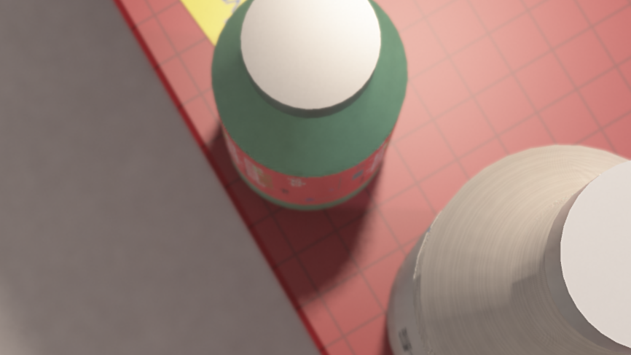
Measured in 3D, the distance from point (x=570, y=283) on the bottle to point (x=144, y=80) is 89.3 centimeters.
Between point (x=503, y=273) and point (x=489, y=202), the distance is 2.4 centimeters.
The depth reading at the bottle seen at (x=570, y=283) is 26.8 centimeters.
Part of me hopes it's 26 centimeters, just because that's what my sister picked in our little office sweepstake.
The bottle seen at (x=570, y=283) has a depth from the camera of 26.8 centimeters.
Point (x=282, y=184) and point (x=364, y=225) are 5.9 centimeters apart.
